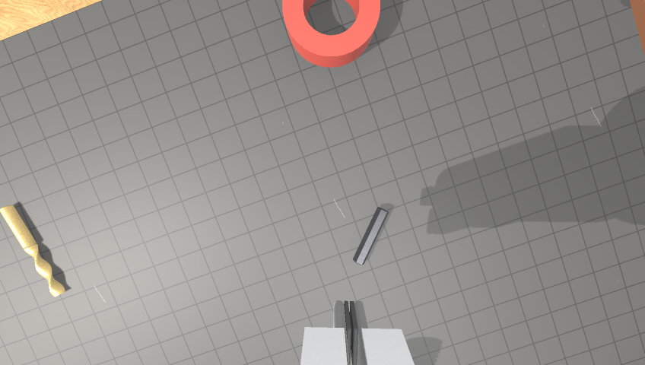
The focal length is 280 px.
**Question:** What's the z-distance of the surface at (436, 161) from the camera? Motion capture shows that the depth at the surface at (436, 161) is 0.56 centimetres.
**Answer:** That 0.56 centimetres doesn't fit this picture. I'd estimate 18.3 centimetres.

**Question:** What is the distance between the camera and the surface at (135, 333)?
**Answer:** ~19.5 centimetres.

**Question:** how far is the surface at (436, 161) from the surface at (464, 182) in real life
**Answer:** ~2.3 centimetres.

